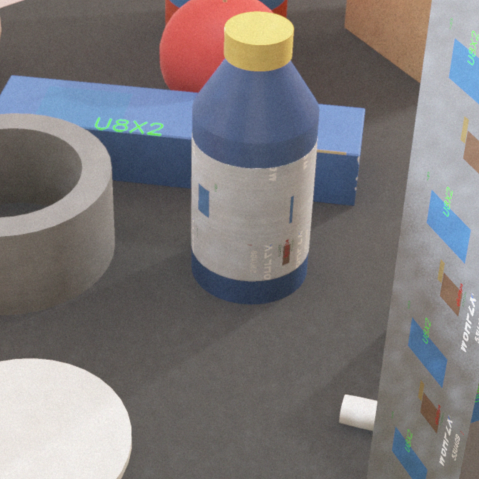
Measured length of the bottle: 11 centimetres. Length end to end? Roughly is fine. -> 11 centimetres
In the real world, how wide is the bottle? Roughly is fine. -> ~4 centimetres
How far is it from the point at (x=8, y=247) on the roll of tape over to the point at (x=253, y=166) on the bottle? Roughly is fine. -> ~9 centimetres
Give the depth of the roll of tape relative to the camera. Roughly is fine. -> ~43 centimetres
